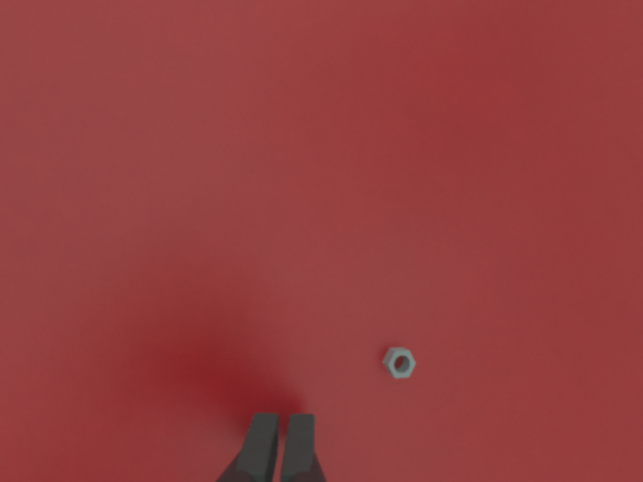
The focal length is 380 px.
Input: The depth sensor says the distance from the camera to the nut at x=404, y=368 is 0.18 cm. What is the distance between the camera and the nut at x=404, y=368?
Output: 0.18 cm can't be right. It looks like about 14.2 cm.
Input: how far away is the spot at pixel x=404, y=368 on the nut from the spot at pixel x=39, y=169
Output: 13.7 cm
